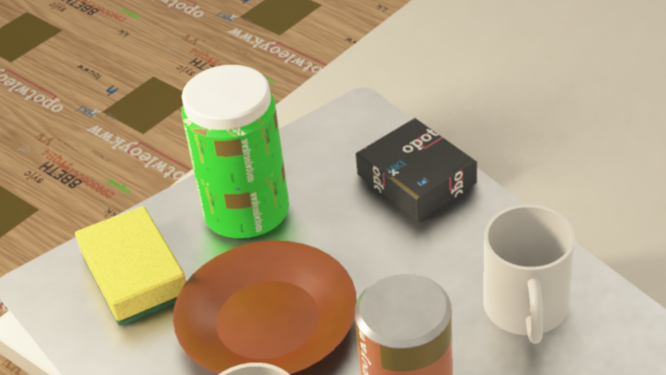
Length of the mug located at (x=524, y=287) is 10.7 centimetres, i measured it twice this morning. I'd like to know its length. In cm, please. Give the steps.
True span: about 10.7 cm (your figure)
There's nothing to calculate: the length is 10.7 cm.
